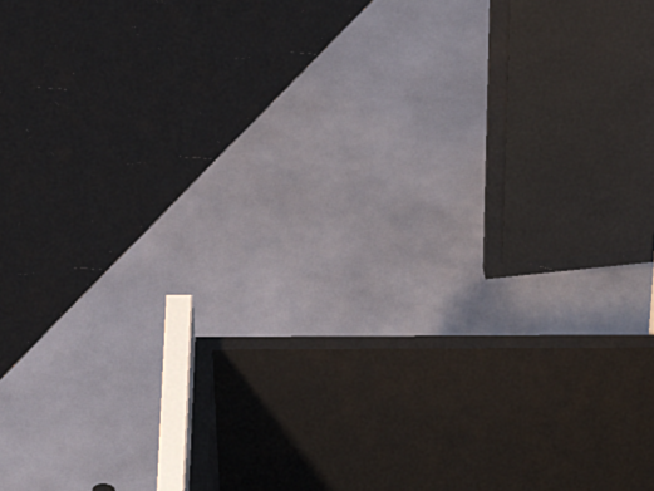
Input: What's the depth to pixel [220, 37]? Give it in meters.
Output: 3.19 m
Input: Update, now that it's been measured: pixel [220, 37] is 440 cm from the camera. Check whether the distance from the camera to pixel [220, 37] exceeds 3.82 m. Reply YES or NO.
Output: YES
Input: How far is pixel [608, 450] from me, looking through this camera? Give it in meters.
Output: 2.41 m
